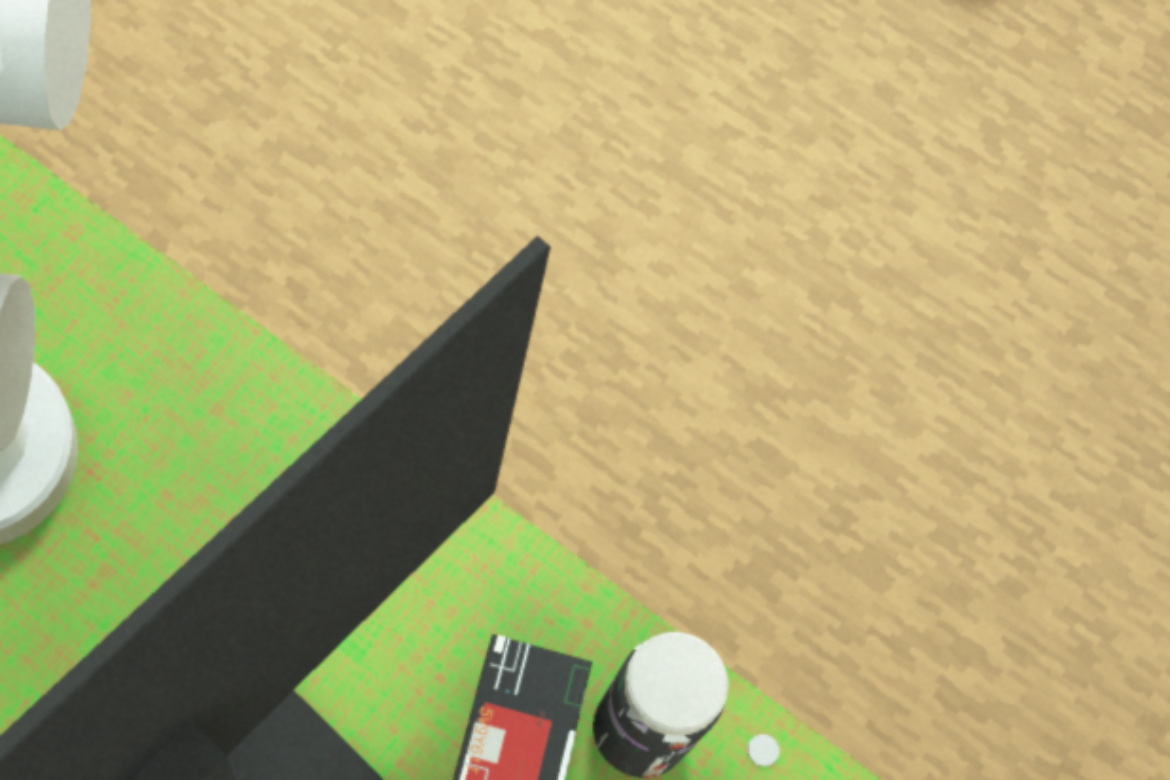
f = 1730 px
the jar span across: 2.3 inches
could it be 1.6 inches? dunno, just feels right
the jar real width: 2.3 inches
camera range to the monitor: 33.3 inches
